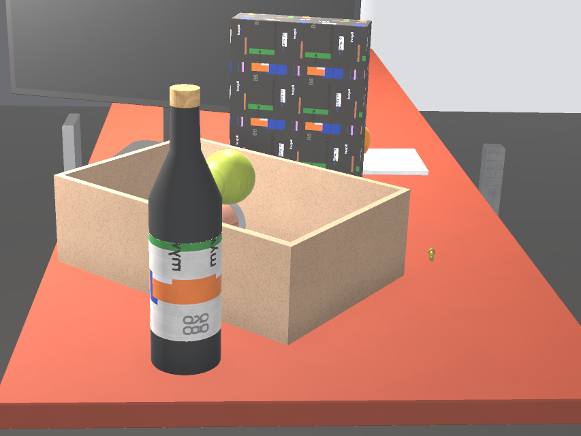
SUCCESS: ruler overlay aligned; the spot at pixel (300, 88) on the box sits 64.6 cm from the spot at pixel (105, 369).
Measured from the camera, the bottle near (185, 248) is 124.2 cm away.
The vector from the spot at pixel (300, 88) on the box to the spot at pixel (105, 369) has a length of 64.6 cm.
